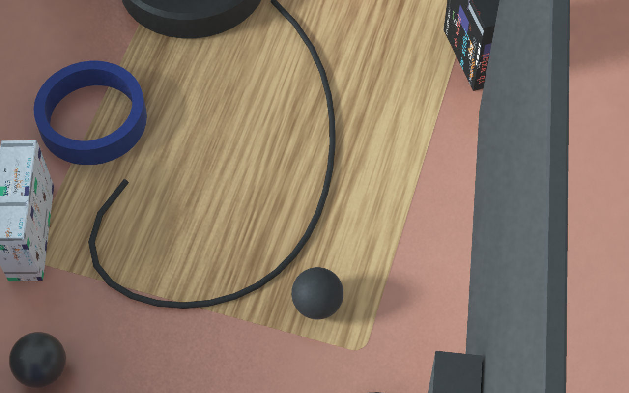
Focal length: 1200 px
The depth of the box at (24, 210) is 93.1 centimeters.
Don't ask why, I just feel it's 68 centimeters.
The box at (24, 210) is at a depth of 93.1 centimeters.
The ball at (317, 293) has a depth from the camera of 92.8 centimeters.
